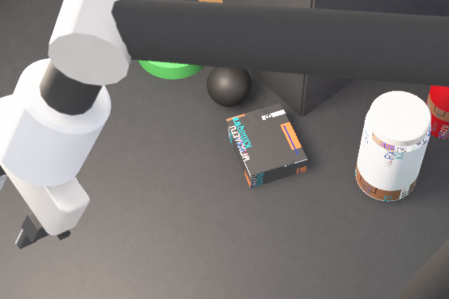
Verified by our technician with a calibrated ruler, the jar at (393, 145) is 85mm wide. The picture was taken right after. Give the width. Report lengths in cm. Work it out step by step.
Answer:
Physical size: about 8.5 cm (given)
Answer: 8.5 cm
